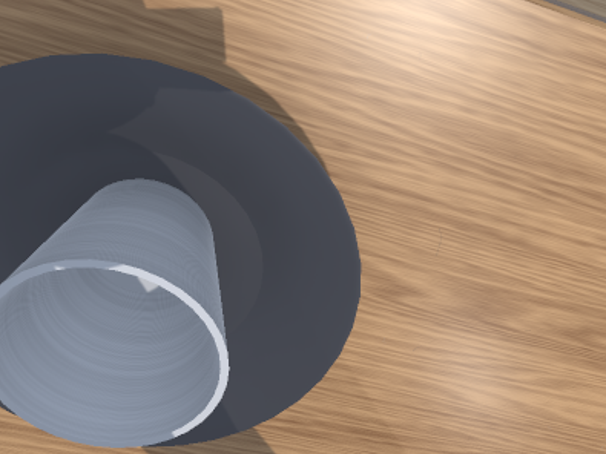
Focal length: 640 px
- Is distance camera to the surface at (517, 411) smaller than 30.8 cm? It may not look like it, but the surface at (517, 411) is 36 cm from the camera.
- No.
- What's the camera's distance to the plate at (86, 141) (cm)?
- The depth is 26.4 cm.
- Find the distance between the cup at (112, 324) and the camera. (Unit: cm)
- That's 28.1 cm.
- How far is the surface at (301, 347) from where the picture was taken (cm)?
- The camera is 30.9 cm from the surface at (301, 347).
